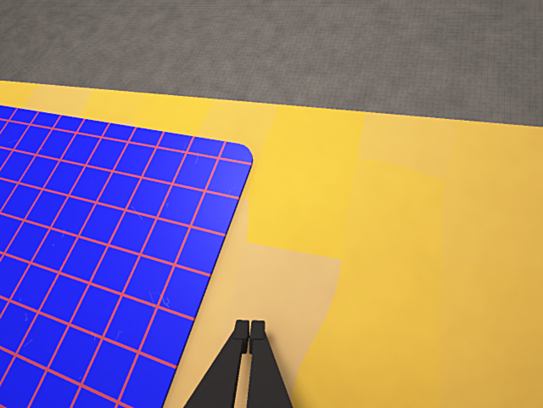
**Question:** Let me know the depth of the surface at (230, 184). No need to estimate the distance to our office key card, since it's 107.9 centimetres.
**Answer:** 22.3 centimetres

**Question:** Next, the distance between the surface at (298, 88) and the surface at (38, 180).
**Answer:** 96.7 centimetres

